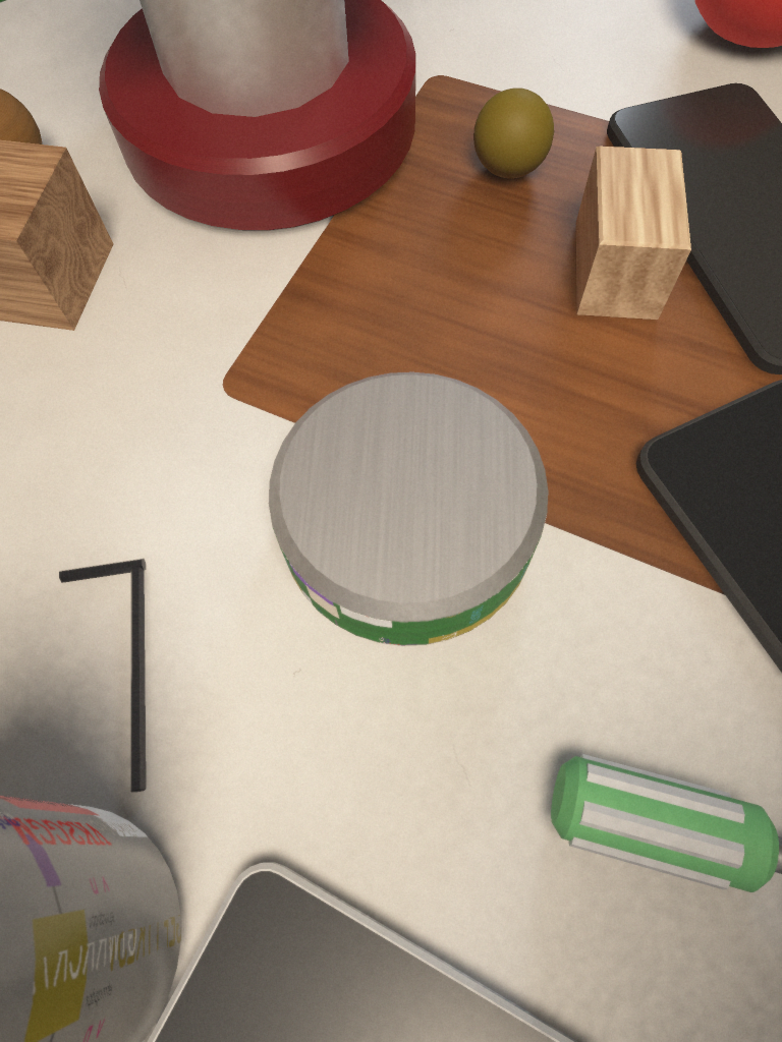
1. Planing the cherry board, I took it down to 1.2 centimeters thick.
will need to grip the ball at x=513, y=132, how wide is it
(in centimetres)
Approximately 3.2 centimeters.
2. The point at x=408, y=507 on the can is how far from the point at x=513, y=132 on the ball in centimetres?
Approximately 17.7 centimeters.
